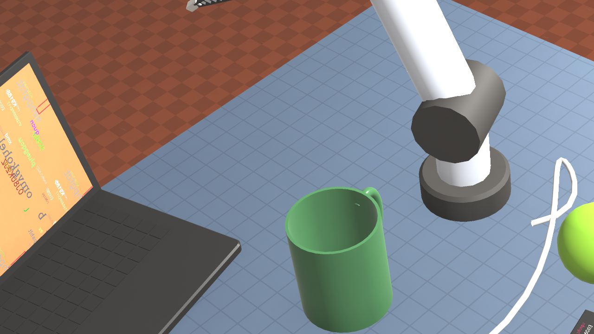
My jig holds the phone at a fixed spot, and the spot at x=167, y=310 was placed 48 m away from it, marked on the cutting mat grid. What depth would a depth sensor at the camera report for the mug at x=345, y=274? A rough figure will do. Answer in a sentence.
It's 45 inches away.
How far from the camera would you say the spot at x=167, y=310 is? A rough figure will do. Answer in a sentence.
Roughly 48 inches. The 48 m figure must have the wrong number or unit.
